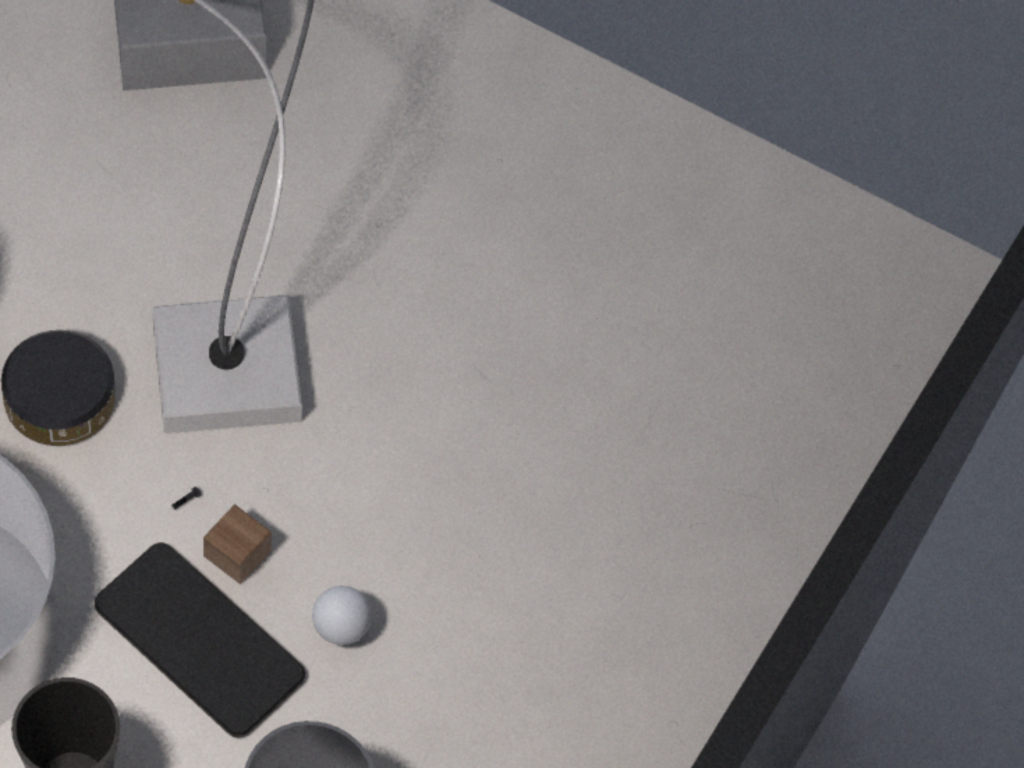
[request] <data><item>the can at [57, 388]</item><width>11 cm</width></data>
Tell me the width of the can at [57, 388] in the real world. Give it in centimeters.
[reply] 11
